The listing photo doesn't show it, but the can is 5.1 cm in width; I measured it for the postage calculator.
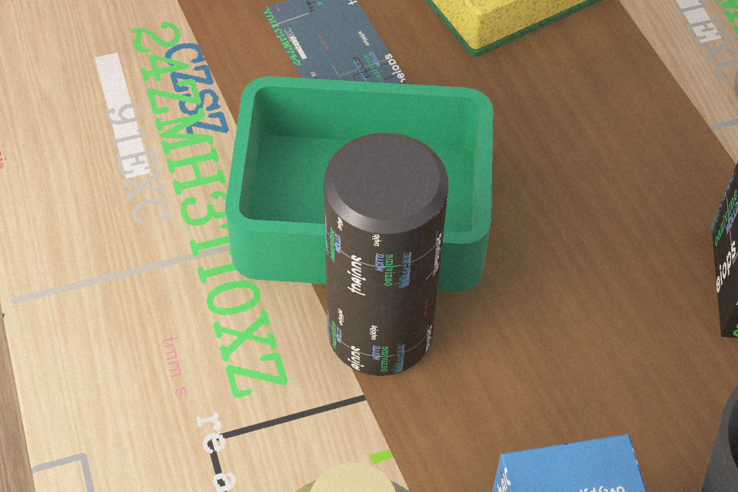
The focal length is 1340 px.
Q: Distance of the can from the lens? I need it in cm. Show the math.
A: Physical size ~ 5.1 cm (from the question)
Opposite edges: (325, 254), (440, 254)
Size in pixels = 440 - 325 = 115 px
Depth = focal length * physical size / size in pixels = 1340 * 5.1 / 115 = 59.4 cm
